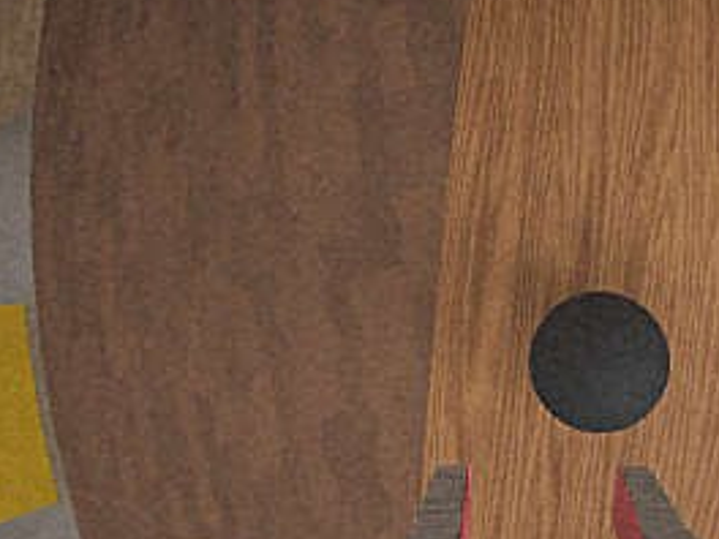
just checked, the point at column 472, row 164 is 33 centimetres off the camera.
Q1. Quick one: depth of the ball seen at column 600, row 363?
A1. about 22.5 centimetres

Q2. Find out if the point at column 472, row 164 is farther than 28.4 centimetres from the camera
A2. yes

